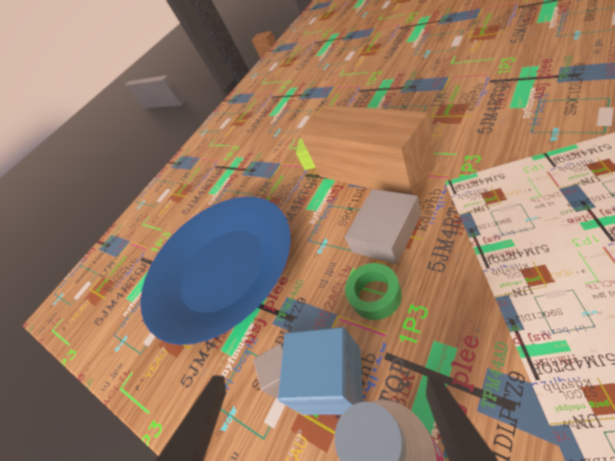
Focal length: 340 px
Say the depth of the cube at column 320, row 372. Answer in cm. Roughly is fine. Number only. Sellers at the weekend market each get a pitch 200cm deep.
25
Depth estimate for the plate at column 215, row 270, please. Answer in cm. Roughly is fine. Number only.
43
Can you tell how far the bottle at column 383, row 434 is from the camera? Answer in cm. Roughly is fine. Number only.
15
